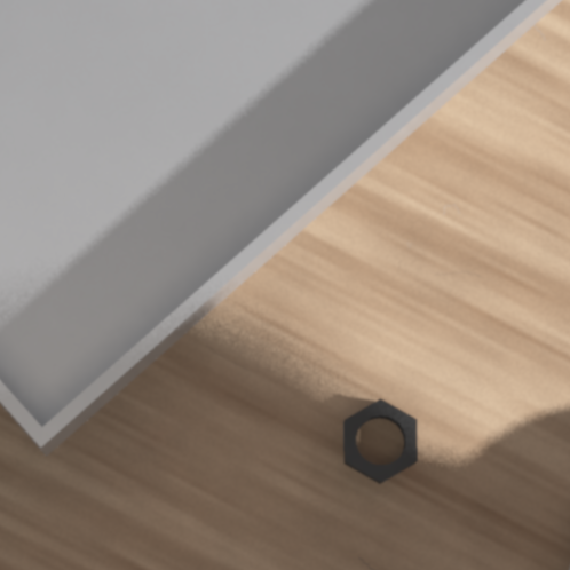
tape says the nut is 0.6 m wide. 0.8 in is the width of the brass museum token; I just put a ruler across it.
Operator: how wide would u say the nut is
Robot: Roughly 0.6 in. The 0.6 m figure must have the wrong number or unit.
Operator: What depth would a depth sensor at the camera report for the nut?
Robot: around 33.7 in
